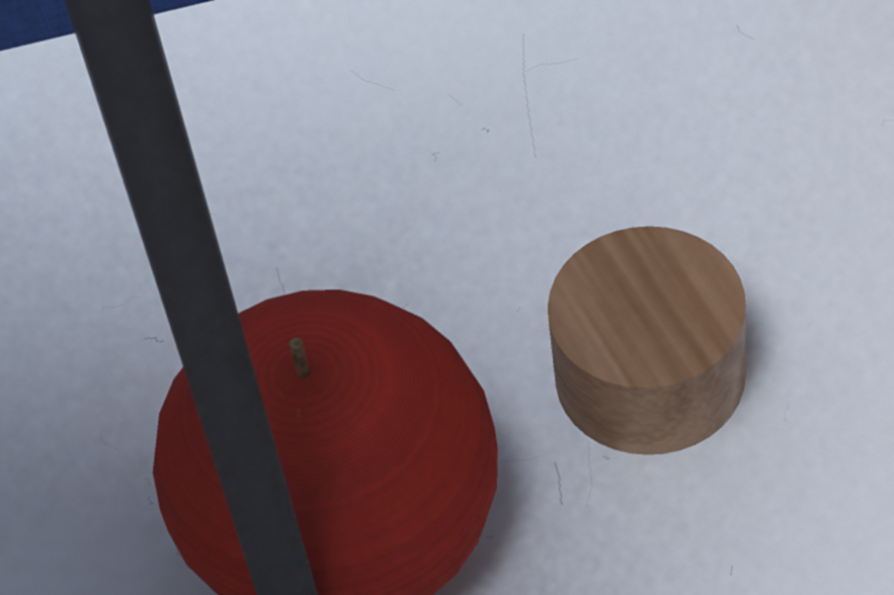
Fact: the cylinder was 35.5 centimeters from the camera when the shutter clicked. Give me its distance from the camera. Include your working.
Depth: about 35.5 cm (given)
So the depth is 35.5 cm.
